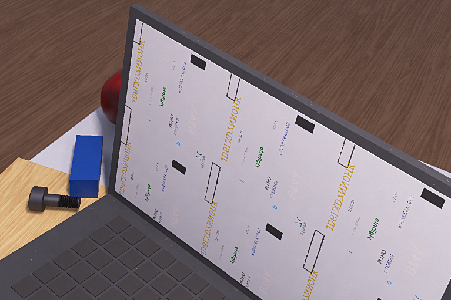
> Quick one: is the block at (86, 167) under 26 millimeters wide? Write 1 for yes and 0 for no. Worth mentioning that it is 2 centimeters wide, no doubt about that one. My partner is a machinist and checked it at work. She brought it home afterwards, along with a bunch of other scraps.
1
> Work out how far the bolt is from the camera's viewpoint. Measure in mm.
about 438 millimeters
